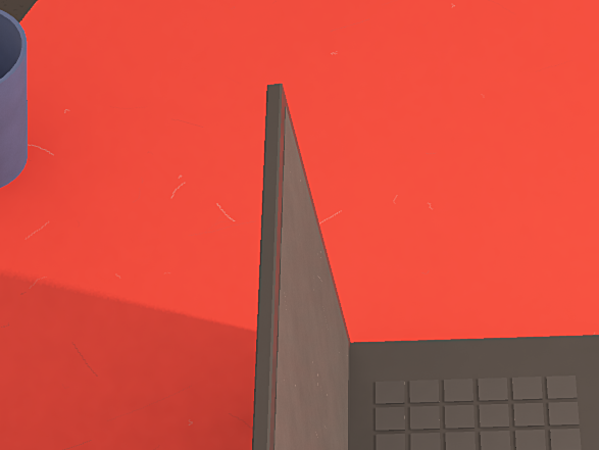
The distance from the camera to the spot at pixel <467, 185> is 1.47 m.
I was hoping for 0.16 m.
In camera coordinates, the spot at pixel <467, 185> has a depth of 1.47 m.
